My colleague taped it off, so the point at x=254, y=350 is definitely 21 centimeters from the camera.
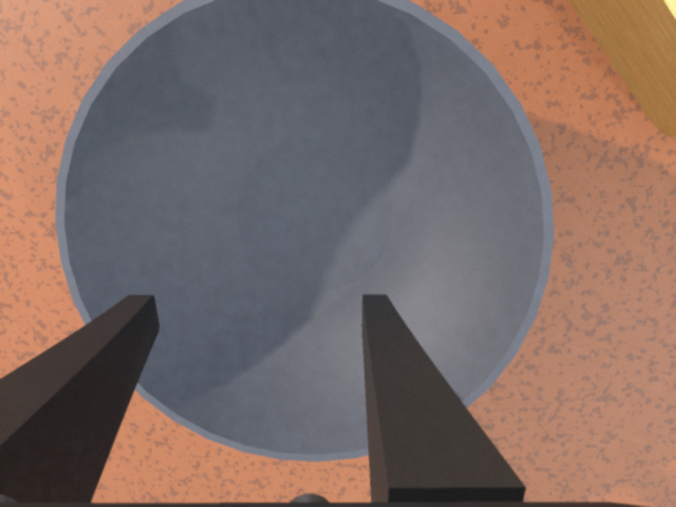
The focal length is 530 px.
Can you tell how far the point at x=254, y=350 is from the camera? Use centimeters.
21 centimeters

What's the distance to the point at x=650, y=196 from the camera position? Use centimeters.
20 centimeters

